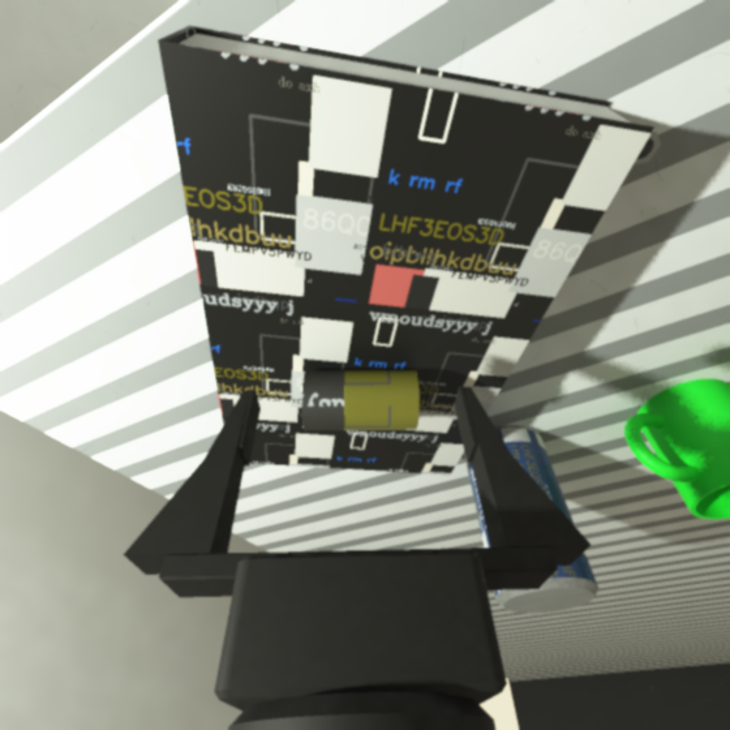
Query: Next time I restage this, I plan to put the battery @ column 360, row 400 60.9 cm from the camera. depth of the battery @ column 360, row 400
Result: 20.8 cm
